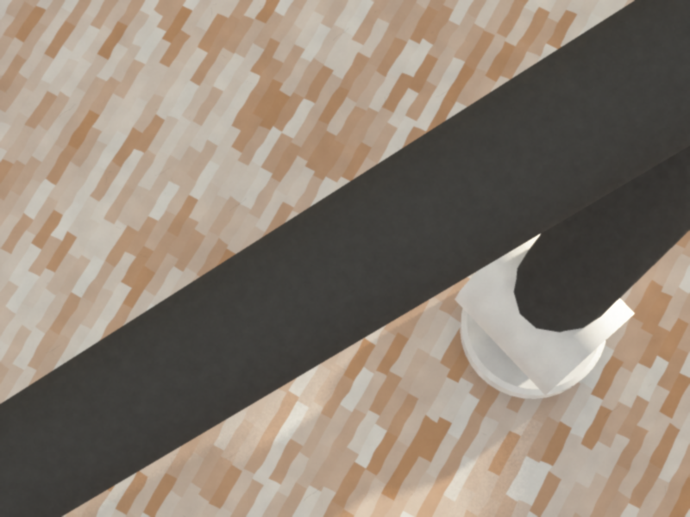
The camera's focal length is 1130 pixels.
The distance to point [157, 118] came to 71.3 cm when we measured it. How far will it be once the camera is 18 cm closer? 53.3 cm
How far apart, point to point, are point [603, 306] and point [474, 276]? about 7.1 cm
